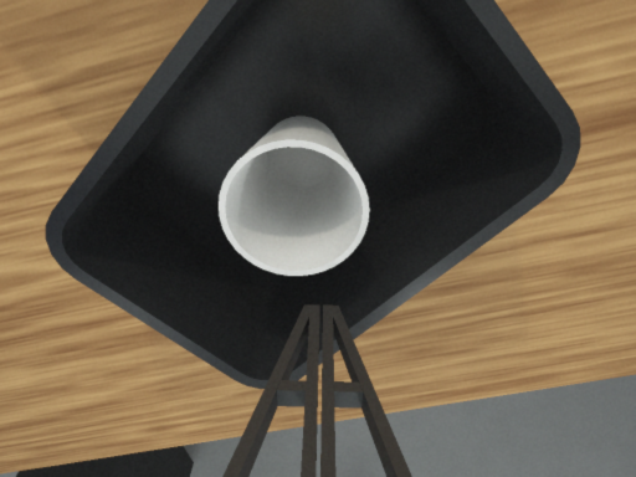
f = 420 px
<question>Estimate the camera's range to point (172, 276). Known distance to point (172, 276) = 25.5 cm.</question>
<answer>25.5 cm.</answer>
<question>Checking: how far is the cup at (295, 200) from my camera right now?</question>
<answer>26.1 cm.</answer>
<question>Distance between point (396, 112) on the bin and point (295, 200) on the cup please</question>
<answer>8.2 cm.</answer>
